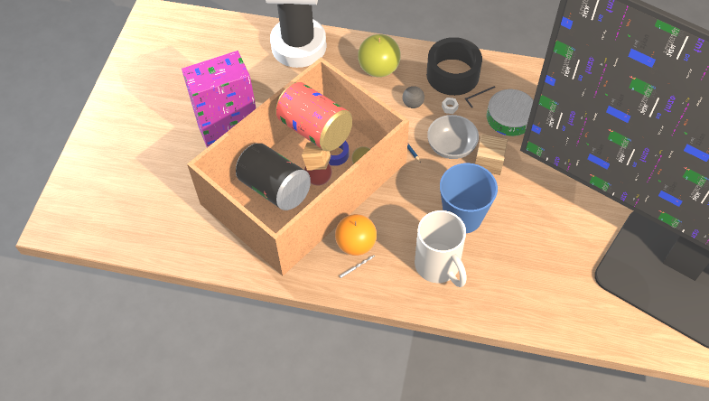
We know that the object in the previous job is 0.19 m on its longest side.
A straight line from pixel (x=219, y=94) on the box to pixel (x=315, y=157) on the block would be 0.19 m long.
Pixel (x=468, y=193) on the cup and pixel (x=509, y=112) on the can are 0.18 m apart.
